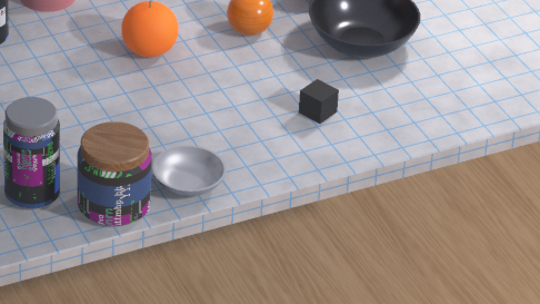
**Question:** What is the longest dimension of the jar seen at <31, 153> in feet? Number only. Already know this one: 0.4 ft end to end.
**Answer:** 0.4

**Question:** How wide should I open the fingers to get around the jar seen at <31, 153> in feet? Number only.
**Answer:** 0.2

